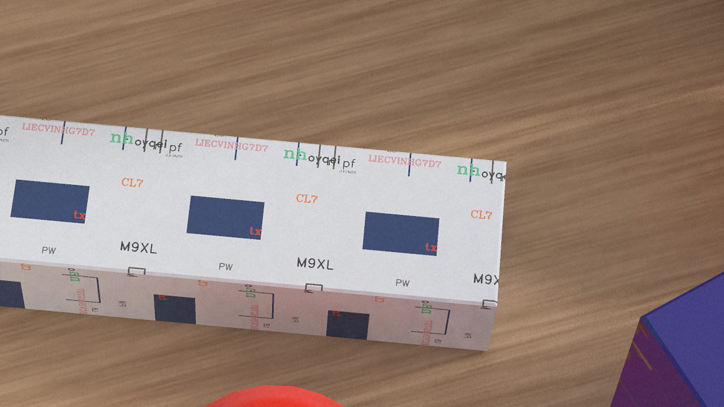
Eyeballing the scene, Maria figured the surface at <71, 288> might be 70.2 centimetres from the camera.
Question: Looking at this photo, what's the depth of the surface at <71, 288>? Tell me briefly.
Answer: The depth of the surface at <71, 288> is 79.7 centimetres.

